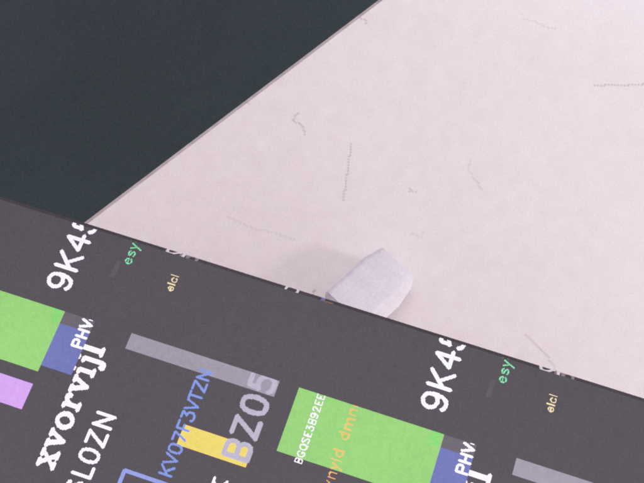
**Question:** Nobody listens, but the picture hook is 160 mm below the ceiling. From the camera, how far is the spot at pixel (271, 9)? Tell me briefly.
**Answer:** About 825 mm.

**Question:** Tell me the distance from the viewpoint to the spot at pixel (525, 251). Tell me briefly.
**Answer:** That's 365 mm.

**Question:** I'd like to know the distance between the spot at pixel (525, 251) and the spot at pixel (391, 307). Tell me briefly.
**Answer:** Close to 47 mm.

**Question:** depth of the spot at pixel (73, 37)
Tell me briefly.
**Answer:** 685 mm, roughly.

